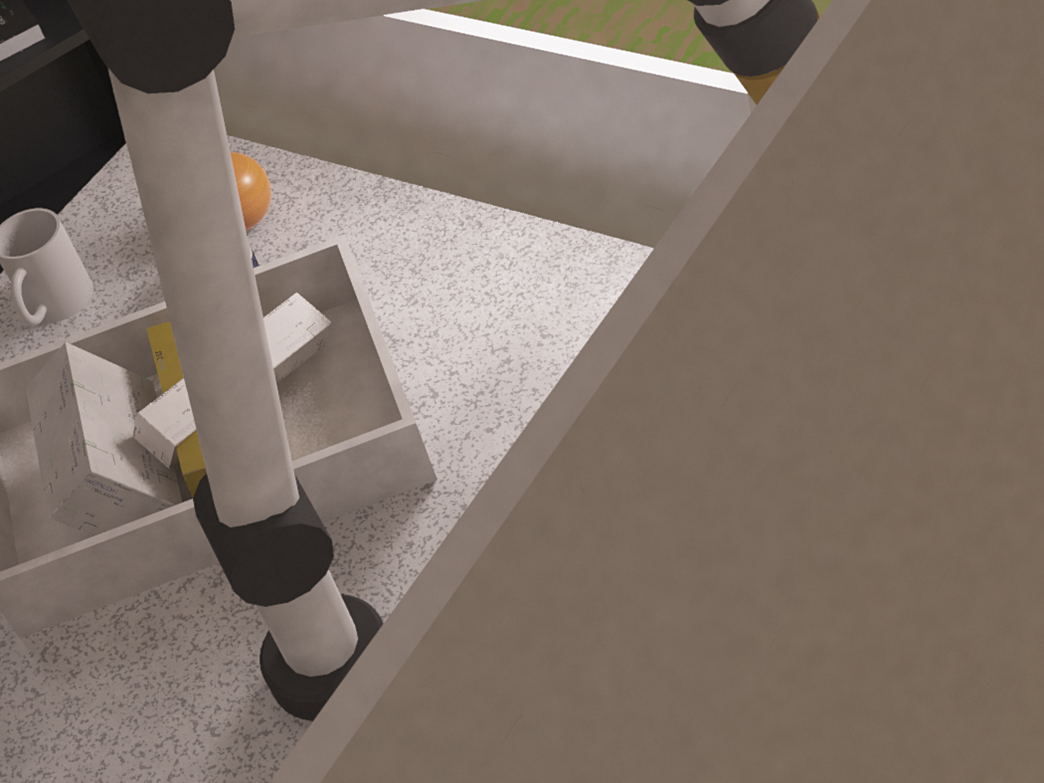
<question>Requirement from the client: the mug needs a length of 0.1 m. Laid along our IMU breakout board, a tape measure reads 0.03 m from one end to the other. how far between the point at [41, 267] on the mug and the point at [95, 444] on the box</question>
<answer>Roughly 0.3 m</answer>
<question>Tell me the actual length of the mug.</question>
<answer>Roughly 0.11 m</answer>
